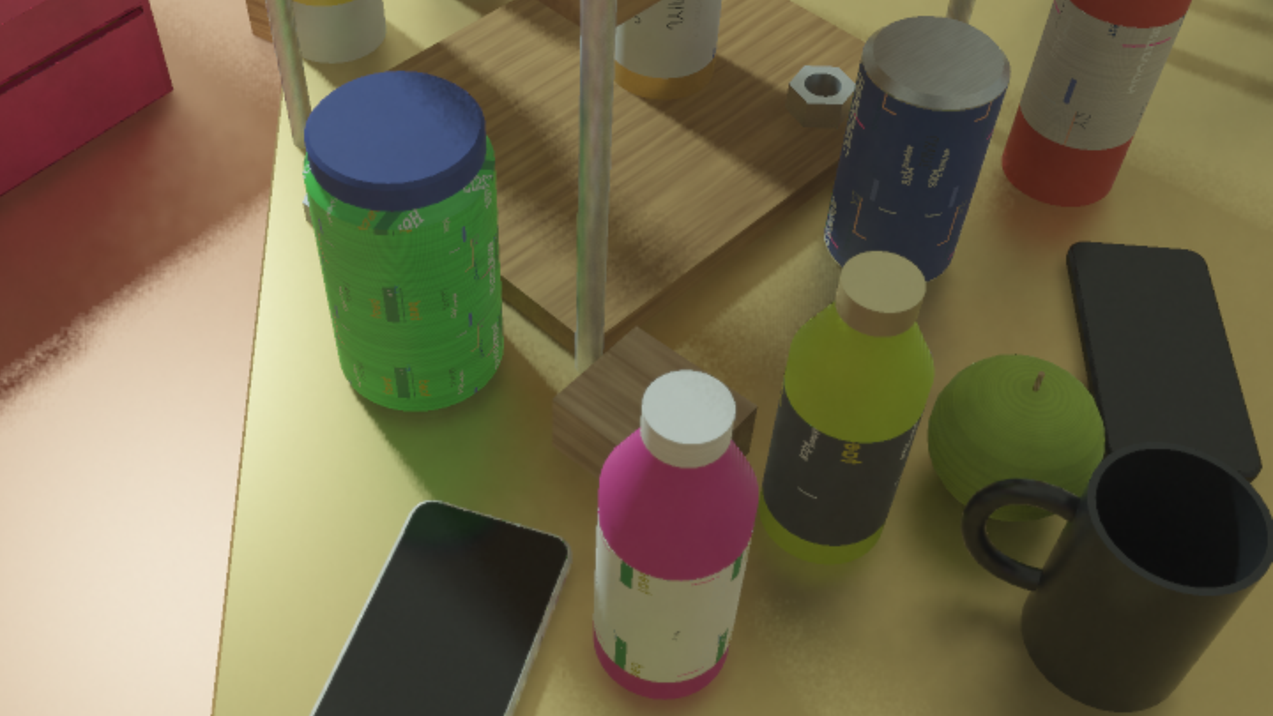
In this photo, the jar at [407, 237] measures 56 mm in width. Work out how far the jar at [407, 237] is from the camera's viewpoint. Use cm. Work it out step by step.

Real size = 5.6 cm (from the question)
Edge pixels: (318, 258), (497, 223)
Size in the image = √((497 - 318)² + (258 - 223)²) = 182 px
Focal length ≈ 1340 px
Depth = focal length · real size / size in the image = 1340 · 5.6 / 182 = 41.2 cm
